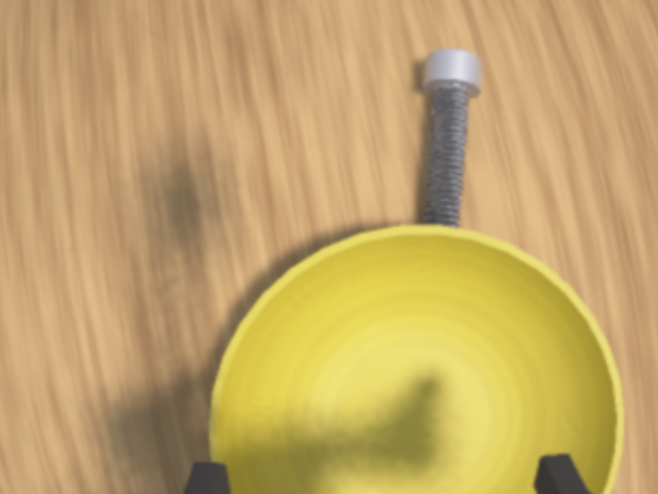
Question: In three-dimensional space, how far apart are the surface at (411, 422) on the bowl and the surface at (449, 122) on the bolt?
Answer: 127 millimetres

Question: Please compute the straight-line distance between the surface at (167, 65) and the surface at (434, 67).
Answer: 129 millimetres

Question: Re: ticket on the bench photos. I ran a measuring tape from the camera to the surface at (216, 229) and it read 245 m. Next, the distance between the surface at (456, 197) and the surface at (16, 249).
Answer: 218 millimetres

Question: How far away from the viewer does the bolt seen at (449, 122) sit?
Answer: 219 millimetres

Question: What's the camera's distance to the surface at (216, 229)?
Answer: Roughly 245 millimetres. The 245 m figure must have the wrong number or unit.

